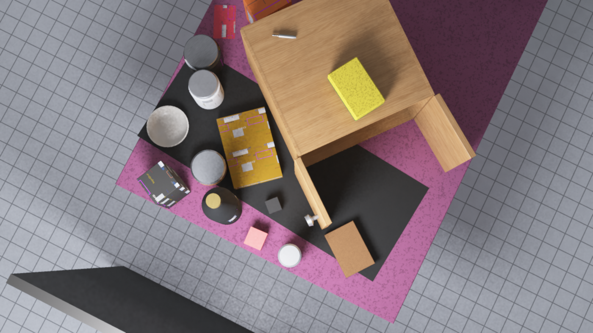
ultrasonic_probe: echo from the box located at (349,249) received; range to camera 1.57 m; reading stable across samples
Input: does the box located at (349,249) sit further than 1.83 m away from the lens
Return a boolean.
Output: False
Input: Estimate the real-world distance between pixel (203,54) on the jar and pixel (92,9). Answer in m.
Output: 0.8
